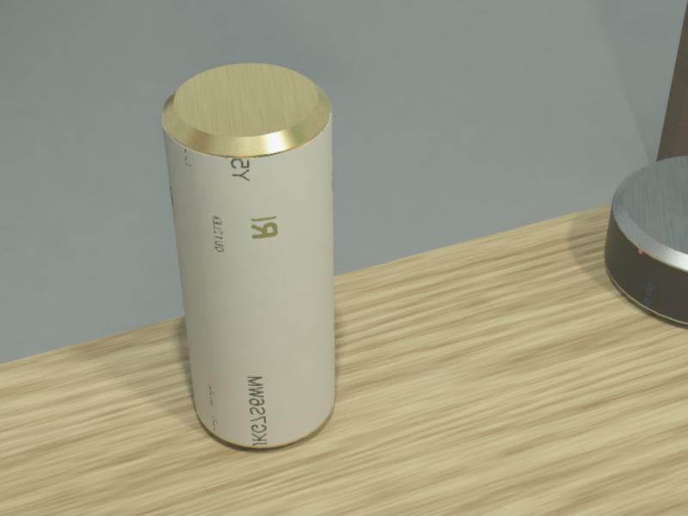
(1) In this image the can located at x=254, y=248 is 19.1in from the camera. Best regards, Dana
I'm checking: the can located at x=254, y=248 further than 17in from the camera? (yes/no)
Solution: yes
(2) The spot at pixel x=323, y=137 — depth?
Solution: 18.7in
